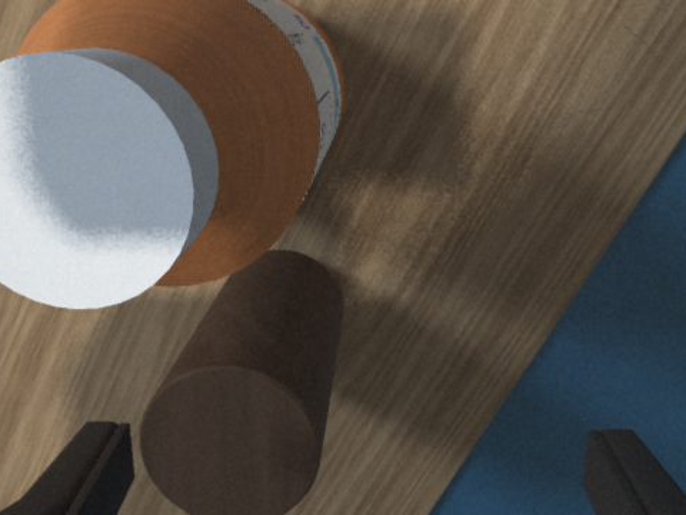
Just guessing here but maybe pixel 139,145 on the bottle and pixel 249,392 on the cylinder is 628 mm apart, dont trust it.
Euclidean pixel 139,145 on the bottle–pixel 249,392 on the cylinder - 68 mm.
